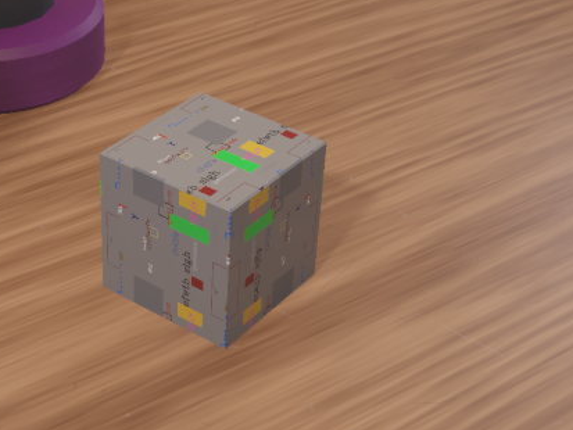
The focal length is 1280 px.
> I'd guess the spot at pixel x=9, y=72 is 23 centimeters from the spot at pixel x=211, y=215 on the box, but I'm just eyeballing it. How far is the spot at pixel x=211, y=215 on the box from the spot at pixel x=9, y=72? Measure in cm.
About 20 centimeters, straight-line.
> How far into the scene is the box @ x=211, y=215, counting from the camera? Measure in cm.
About 46 centimeters from the camera.
